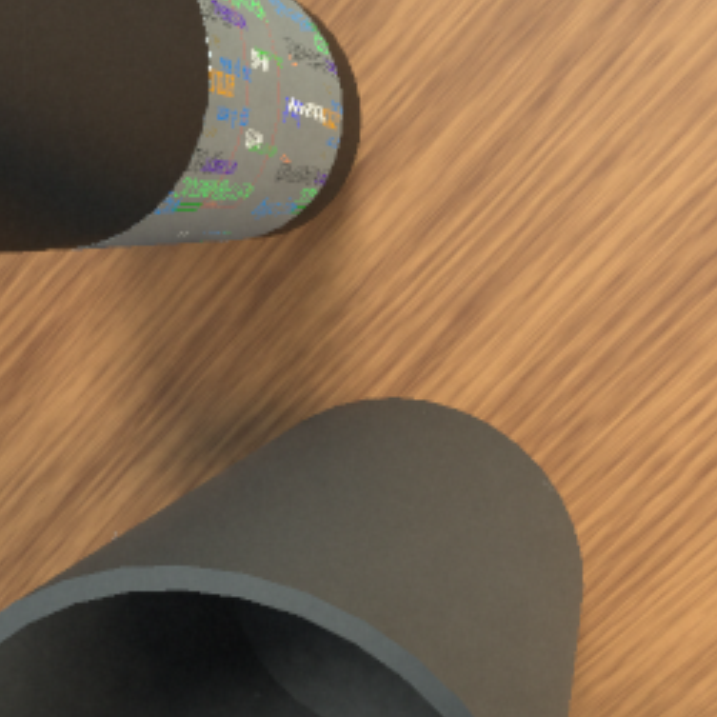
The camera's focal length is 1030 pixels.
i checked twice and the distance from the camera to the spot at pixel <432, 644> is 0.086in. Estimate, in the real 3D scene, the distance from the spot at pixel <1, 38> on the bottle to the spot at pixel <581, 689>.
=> 7in or so.
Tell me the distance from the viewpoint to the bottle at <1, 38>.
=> Estimated at 4.6in.
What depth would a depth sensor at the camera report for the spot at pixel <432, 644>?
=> 0.086in can't be right. It looks like about 4.7in.
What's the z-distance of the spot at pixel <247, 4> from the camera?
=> Its depth is about 6.5in.
